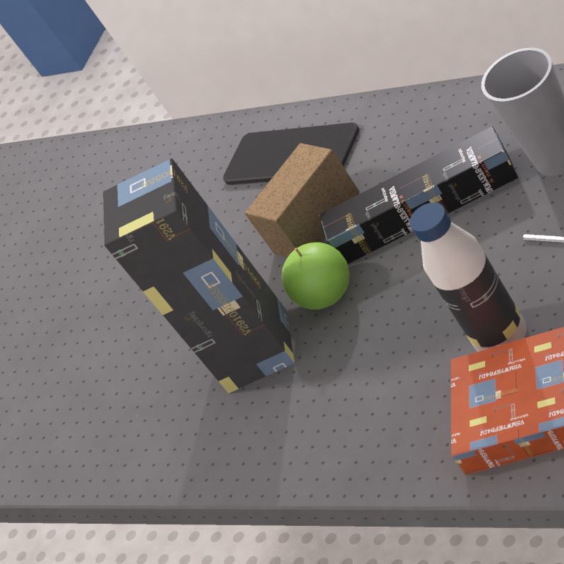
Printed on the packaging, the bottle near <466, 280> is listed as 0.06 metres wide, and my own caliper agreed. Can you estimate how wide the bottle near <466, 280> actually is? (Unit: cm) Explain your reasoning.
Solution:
Physical size ≈ 6.0 cm, as given
So the width is 6.0 cm.
